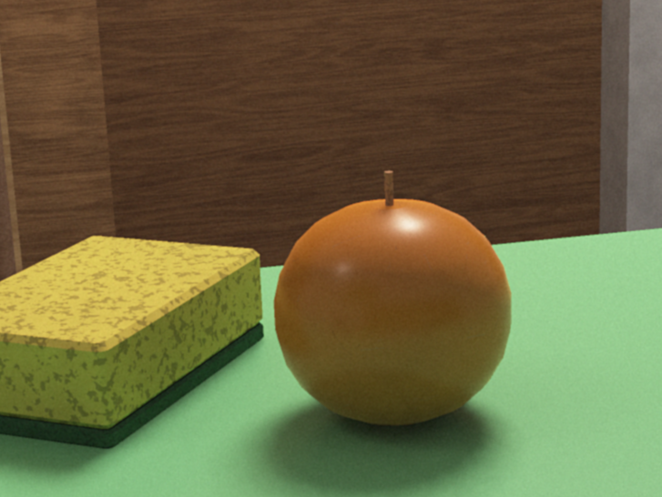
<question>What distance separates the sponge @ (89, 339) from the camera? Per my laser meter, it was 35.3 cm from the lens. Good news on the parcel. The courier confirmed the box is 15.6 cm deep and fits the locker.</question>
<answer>35.3 cm</answer>
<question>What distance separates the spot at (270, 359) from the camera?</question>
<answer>40.9 cm</answer>
